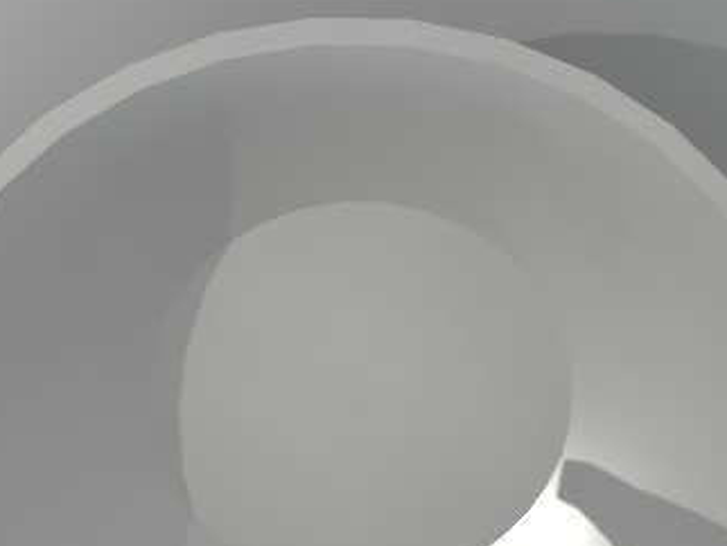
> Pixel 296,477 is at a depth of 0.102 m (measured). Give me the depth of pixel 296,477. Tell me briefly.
0.102 m from the camera.
